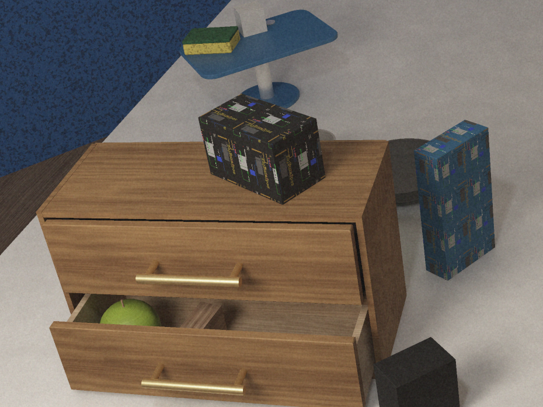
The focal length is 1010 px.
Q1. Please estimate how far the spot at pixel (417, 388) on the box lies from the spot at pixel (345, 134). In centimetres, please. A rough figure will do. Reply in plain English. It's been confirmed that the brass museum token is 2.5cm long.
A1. That's roughly 69cm.

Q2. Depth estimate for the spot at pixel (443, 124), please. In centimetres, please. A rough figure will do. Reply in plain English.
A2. The depth is 164cm.

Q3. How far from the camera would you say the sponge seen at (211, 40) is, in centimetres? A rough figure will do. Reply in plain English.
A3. About 173cm from the camera.

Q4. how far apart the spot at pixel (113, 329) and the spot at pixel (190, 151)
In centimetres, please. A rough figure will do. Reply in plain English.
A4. Straight line: 23cm.

